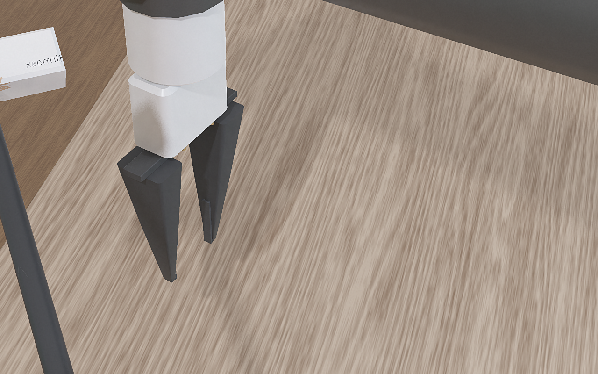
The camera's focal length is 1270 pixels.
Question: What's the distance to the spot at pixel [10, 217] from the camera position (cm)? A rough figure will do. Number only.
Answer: 57

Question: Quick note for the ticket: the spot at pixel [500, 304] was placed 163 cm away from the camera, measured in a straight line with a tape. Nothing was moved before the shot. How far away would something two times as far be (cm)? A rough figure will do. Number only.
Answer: 326

